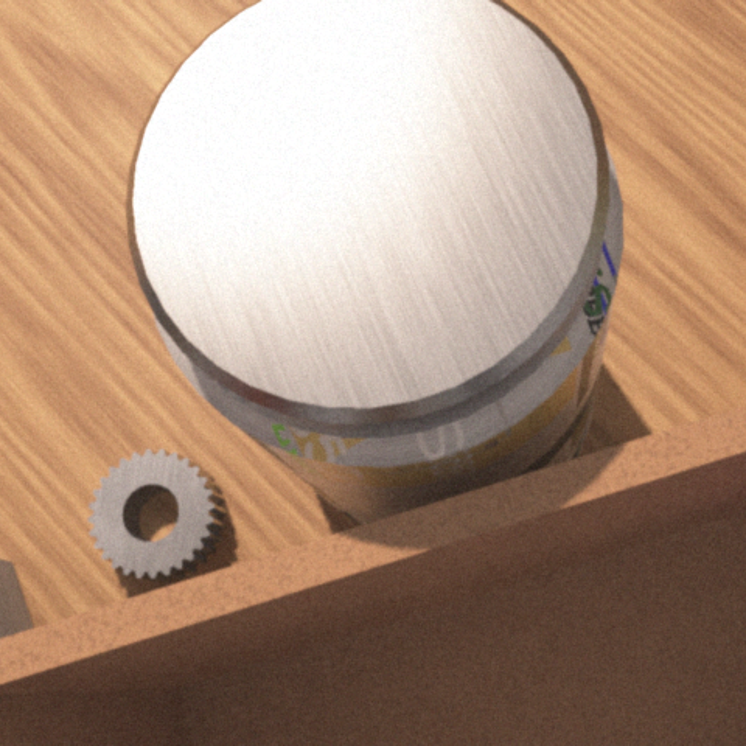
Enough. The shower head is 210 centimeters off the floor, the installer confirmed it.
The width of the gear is 3 centimeters.
